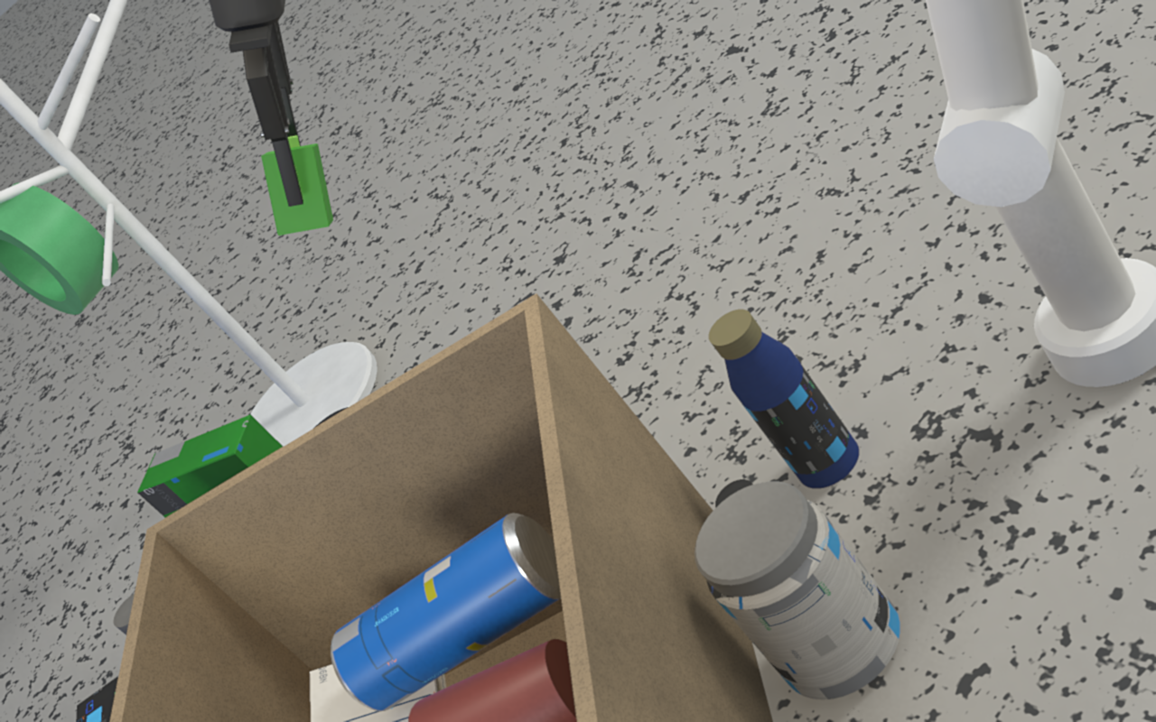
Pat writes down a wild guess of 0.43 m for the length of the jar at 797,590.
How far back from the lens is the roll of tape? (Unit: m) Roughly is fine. About 1.28 m.
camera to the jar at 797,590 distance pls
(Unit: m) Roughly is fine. About 0.83 m.
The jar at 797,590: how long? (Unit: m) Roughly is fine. About 0.13 m.
